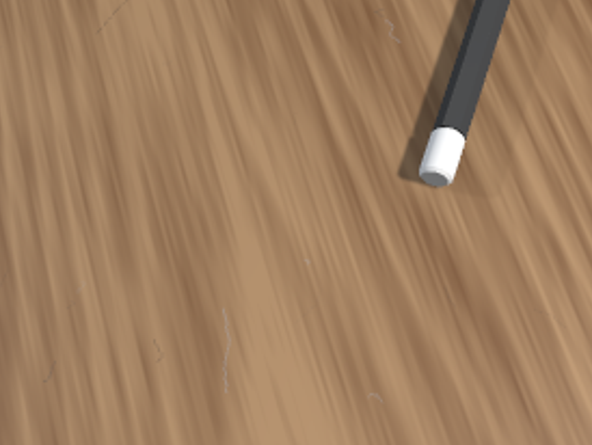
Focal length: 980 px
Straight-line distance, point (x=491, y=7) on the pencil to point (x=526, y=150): 4.3cm.
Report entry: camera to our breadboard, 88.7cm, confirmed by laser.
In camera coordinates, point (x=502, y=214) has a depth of 27.2cm.
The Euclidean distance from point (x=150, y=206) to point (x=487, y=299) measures 9.6cm.
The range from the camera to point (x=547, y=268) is 26.5cm.
